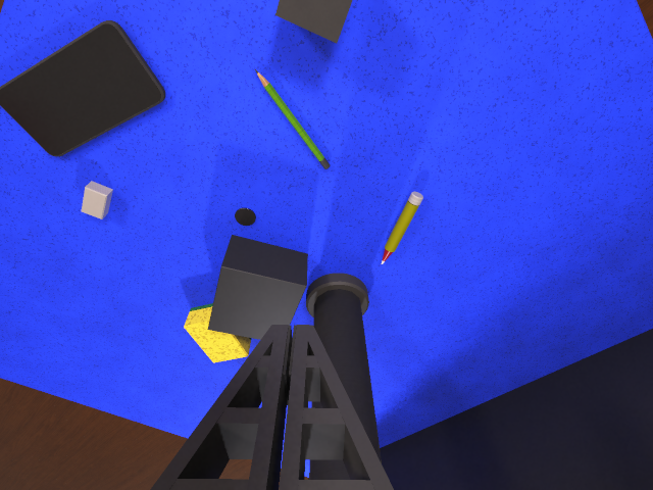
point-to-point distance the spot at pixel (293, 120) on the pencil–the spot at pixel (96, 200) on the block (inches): 9.4
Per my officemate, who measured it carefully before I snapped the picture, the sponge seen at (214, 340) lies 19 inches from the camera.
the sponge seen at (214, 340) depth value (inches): 19
